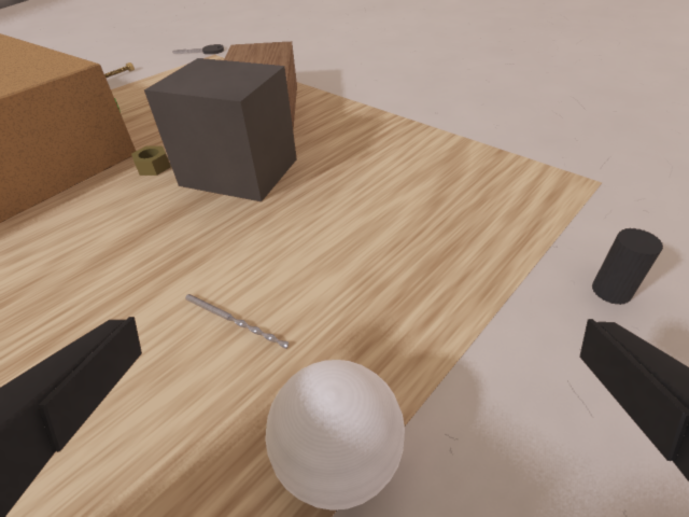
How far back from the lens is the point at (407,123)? 0.307 meters
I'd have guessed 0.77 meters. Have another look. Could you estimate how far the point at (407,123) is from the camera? 0.307 meters
